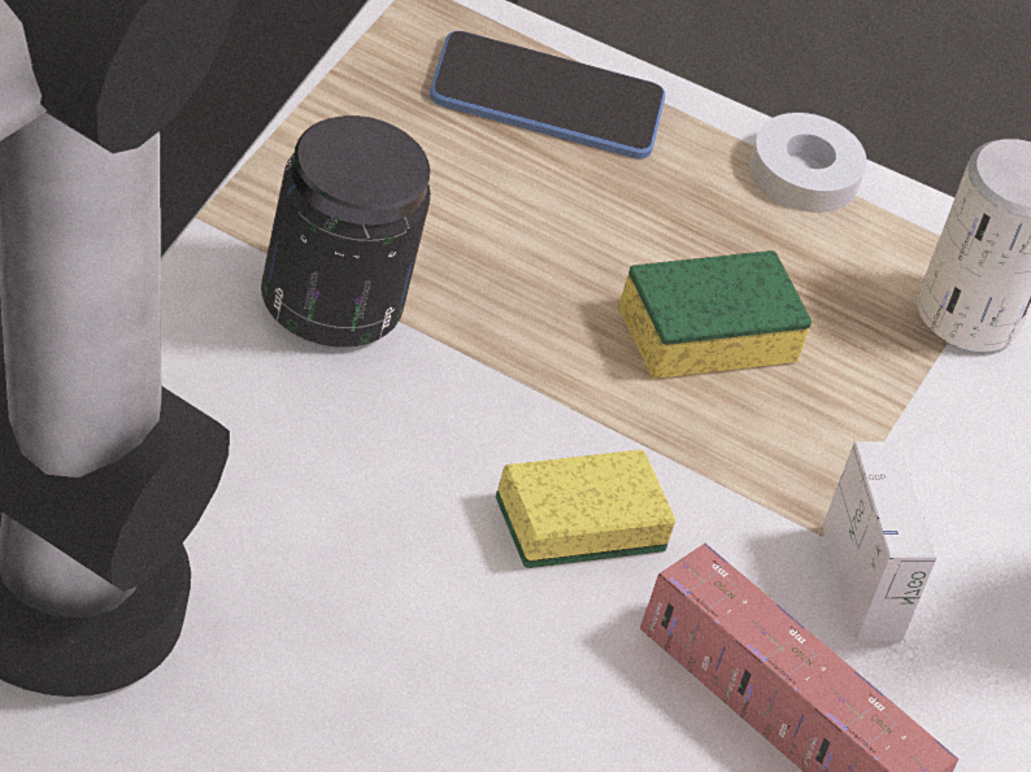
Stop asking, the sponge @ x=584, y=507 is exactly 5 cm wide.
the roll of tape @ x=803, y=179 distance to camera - 192 cm
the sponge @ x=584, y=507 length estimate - 8 cm
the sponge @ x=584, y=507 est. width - 5 cm
